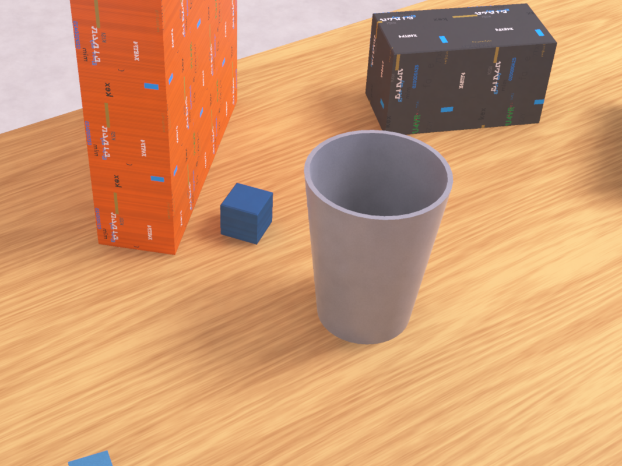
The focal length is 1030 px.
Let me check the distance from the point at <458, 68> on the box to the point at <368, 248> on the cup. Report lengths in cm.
25.5cm
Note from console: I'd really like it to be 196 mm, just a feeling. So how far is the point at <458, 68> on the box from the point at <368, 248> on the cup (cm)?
25.5cm
